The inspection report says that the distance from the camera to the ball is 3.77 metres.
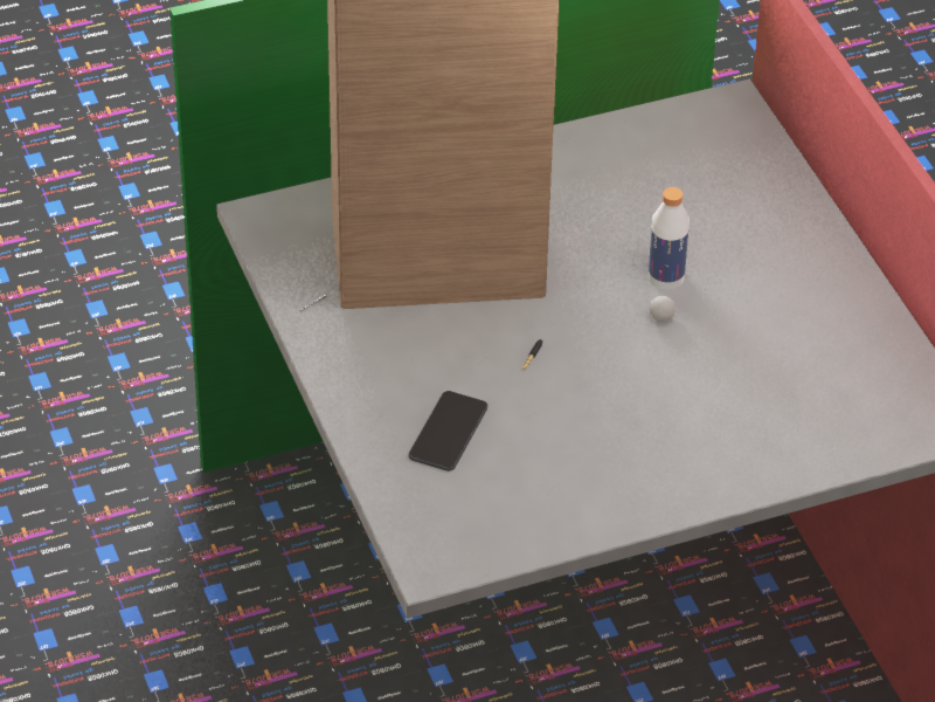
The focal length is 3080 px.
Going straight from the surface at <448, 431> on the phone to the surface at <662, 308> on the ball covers 0.32 metres.
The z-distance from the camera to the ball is 3.77 metres.
